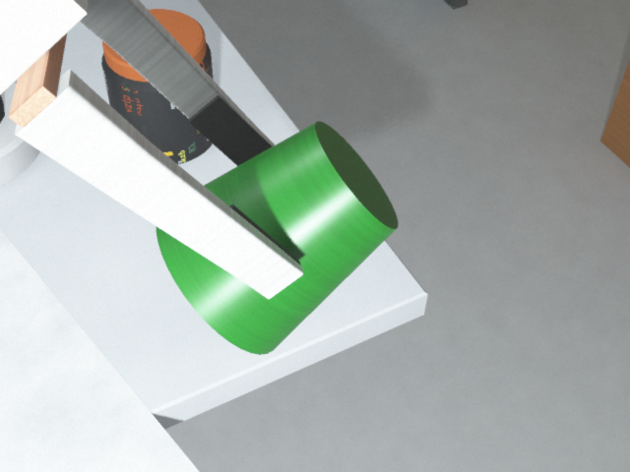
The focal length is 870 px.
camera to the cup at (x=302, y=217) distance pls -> 34.4 cm.
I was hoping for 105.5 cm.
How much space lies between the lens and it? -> I'd estimate 34.4 cm.
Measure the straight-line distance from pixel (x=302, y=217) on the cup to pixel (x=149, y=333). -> Roughly 31.3 cm in a straight line.
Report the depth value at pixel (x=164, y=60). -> The depth is 37.3 cm.
